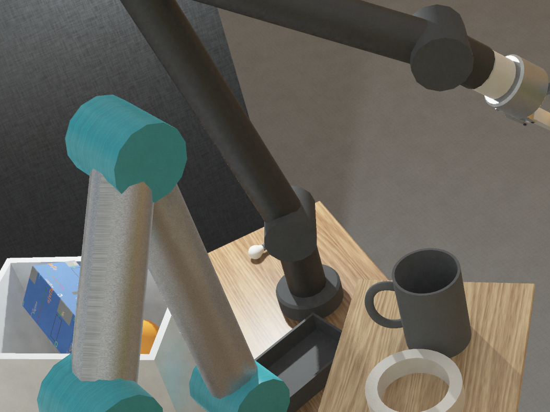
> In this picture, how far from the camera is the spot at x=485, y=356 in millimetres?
1229 millimeters
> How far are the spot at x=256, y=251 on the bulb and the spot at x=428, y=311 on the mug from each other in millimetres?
717 millimeters
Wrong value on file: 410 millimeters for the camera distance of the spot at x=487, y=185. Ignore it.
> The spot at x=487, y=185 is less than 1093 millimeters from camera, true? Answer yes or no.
No
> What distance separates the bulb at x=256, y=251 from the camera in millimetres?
1884 millimeters
